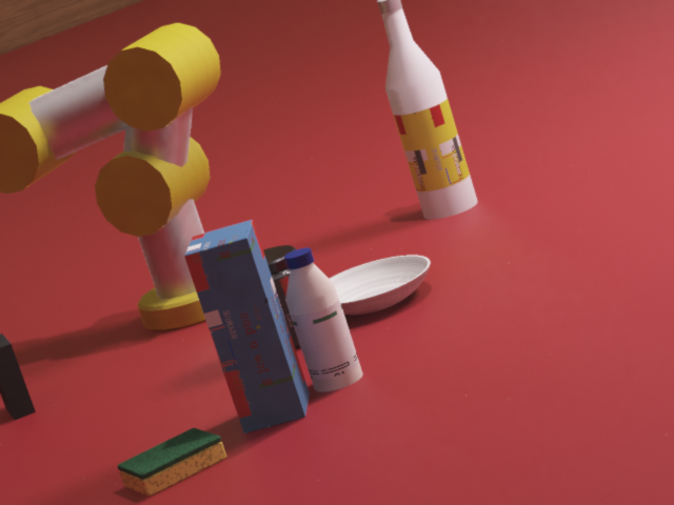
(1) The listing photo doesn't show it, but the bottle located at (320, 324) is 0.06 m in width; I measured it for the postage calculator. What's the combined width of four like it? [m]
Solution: 0.24
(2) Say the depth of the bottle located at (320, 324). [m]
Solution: 2.39
